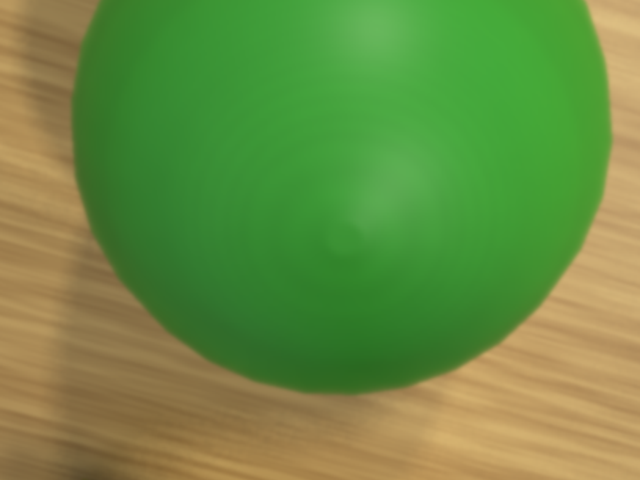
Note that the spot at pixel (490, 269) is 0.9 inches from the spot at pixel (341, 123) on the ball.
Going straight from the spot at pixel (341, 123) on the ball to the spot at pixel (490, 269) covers 0.9 inches.
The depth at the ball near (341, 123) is 3.6 inches.
